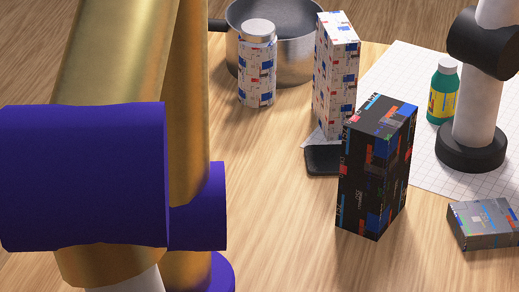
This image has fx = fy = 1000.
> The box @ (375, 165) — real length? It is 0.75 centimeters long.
Roughly 20 centimeters. The 0.75 centimeters figure must have the wrong number or unit.
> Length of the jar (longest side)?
approximately 15 centimeters
